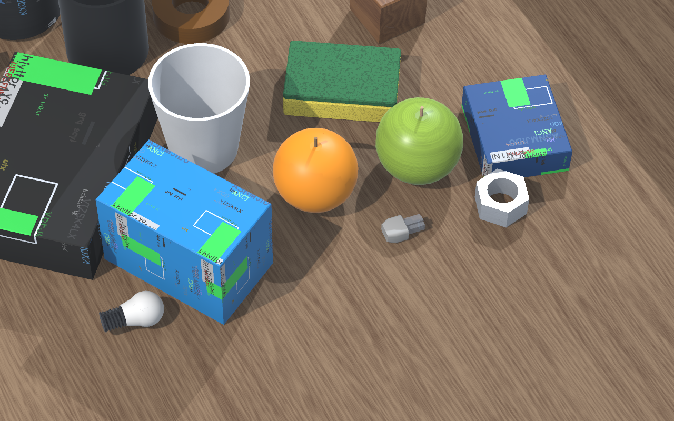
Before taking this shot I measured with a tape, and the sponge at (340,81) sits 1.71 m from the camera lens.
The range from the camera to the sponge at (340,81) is 1.71 m.
